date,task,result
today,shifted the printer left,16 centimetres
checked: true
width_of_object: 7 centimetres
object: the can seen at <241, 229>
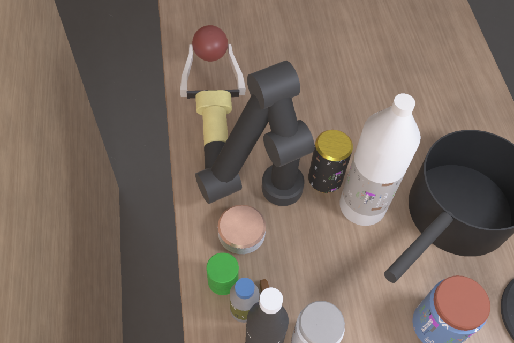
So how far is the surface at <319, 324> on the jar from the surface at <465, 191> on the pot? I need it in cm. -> 38 centimetres
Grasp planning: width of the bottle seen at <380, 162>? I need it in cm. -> 7 centimetres
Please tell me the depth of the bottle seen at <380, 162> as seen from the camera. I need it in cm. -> 75 centimetres
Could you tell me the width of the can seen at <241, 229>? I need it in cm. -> 7 centimetres
